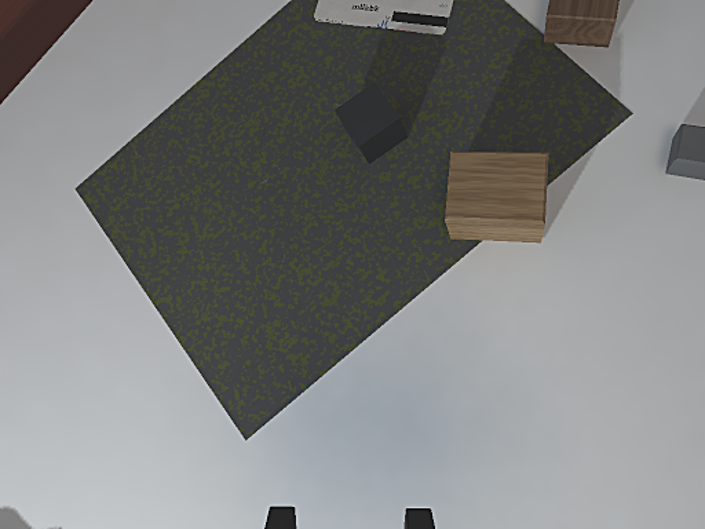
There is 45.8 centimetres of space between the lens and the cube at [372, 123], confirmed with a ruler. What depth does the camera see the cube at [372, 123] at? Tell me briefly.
It's 45.8 centimetres, as stated.
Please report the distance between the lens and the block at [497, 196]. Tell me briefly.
That's 41 centimetres.
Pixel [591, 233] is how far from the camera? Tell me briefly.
44.1 centimetres from the camera.
